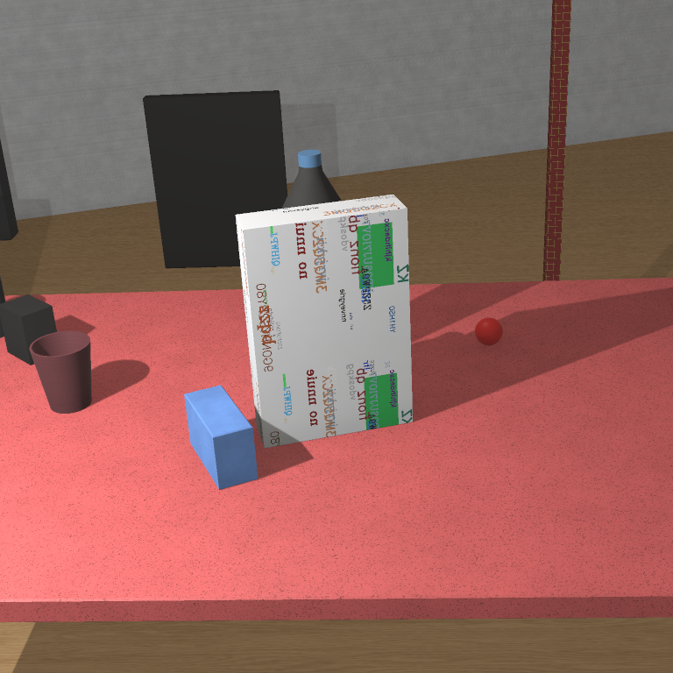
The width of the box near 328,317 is 0.2 m.
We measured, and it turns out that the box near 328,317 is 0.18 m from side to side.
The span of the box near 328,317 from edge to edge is 0.18 m.
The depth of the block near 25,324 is 1.38 m.
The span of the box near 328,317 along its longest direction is 0.27 m.
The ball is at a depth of 1.36 m.
